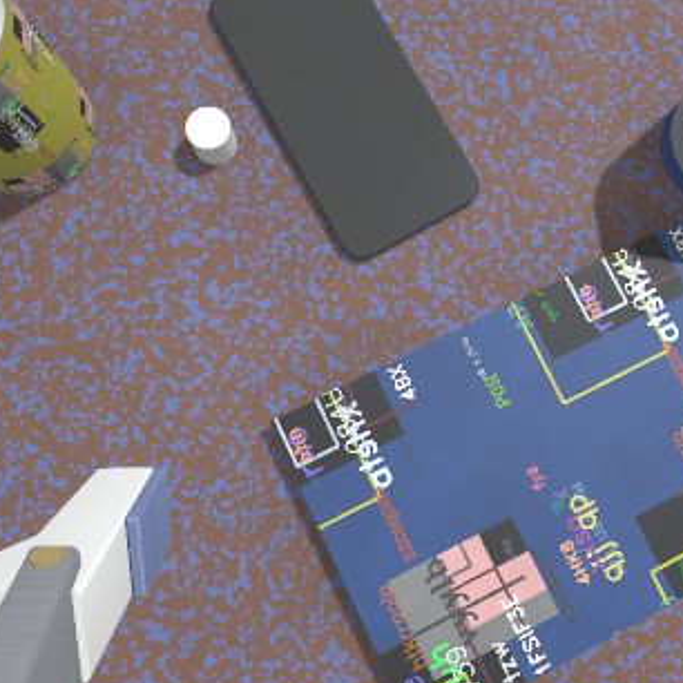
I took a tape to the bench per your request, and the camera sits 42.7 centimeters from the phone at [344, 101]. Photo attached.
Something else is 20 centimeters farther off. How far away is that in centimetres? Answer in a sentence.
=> It works out to 62.7 centimeters.
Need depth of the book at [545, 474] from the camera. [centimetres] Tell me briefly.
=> Depth: 40 centimeters.
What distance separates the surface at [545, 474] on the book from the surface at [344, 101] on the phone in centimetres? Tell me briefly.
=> Straight line: 20.5 centimeters.
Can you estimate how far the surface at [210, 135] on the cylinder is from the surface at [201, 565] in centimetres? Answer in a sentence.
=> It comes to 20 centimeters.
